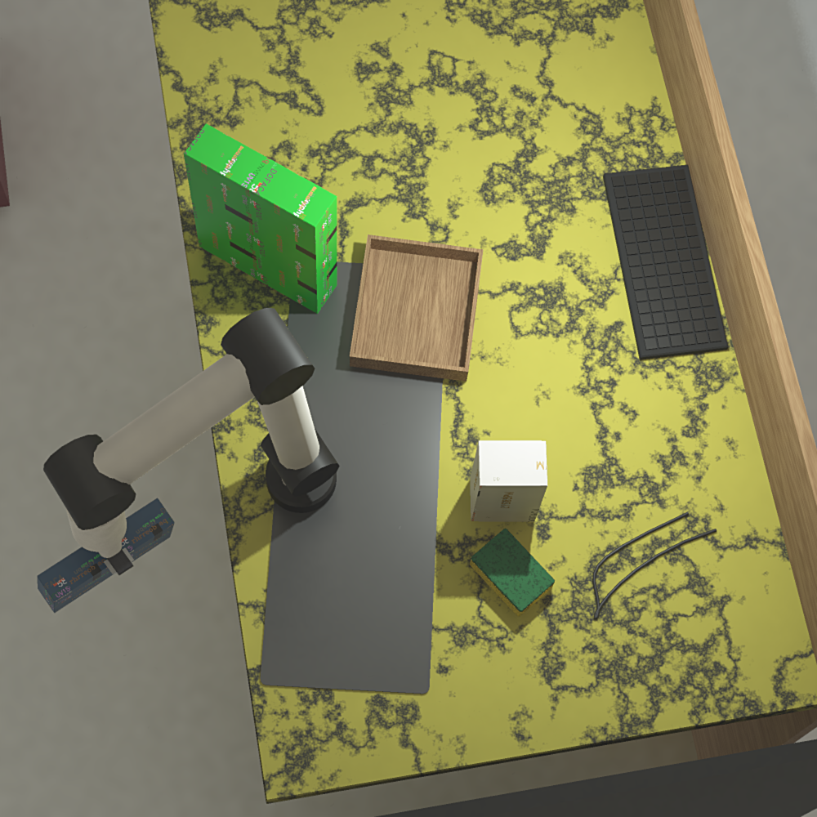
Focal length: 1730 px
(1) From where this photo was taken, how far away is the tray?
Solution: around 2.52 m
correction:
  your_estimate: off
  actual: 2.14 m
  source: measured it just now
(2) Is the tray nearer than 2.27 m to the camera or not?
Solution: yep
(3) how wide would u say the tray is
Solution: around 0.15 m
